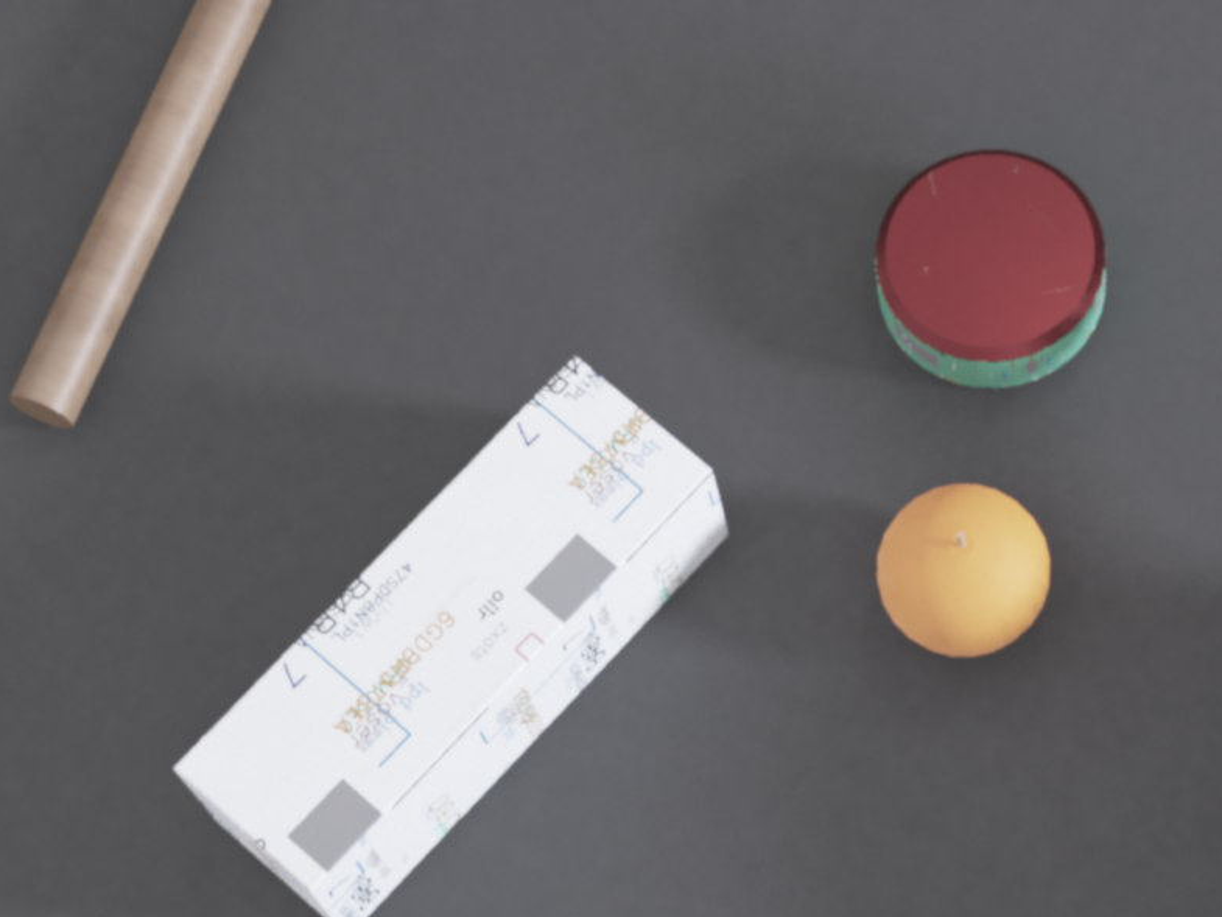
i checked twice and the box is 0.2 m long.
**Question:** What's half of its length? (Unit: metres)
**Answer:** 0.1

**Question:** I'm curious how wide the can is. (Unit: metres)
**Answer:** 0.08

